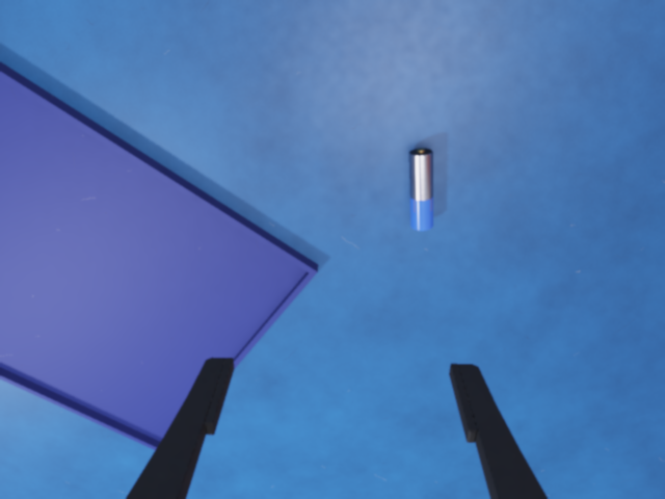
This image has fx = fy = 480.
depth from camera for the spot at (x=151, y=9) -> 0.263 metres.
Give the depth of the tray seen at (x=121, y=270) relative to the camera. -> 0.343 metres.
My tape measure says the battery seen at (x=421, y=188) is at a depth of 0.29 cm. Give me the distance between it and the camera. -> Roughly 0.294 metres. The 0.29 cm figure must have the wrong number or unit.
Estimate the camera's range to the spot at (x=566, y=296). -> 0.346 metres.
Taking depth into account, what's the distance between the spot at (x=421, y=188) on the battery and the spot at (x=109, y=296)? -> 0.236 metres.
